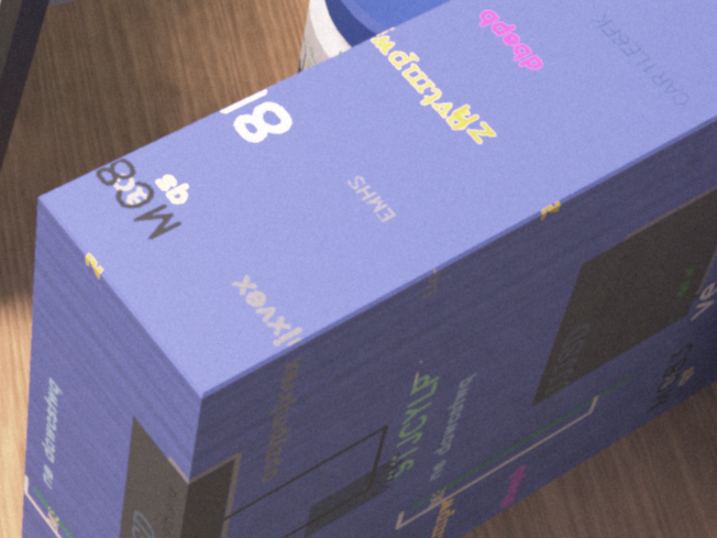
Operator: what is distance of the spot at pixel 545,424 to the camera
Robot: 63.5cm
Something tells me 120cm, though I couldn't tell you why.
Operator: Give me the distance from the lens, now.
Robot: 63.5cm
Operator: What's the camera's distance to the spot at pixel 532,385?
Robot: 60.7cm
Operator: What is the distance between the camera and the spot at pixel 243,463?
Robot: 52.6cm
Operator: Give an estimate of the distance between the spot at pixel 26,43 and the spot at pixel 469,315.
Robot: 14.4cm
